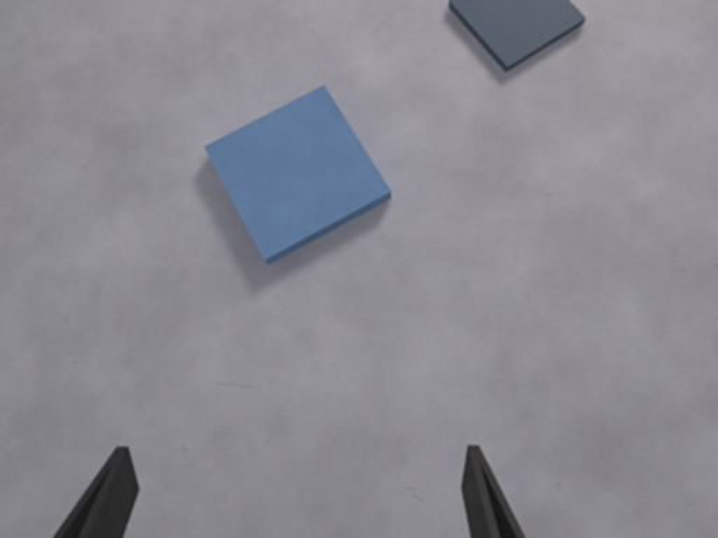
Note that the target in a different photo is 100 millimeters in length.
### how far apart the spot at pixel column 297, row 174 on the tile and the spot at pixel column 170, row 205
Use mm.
It comes to 77 millimeters.

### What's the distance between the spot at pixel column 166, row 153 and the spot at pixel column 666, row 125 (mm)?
I'd say 291 millimeters.

